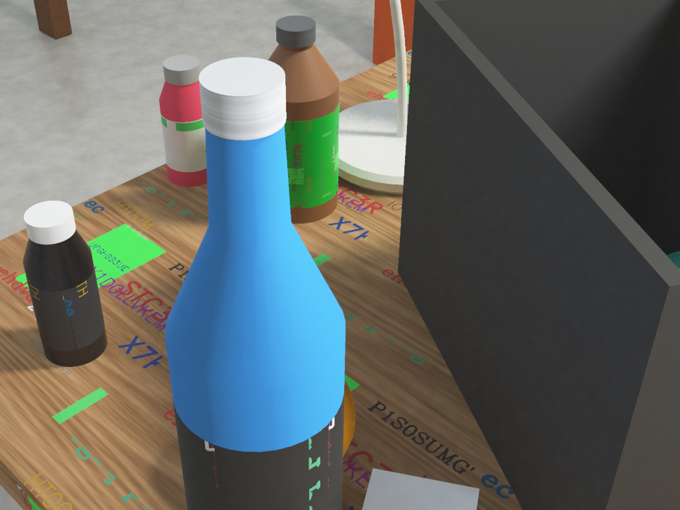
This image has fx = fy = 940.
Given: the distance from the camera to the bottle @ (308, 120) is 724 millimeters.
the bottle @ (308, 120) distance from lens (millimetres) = 724
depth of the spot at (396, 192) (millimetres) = 811
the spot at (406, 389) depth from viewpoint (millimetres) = 629
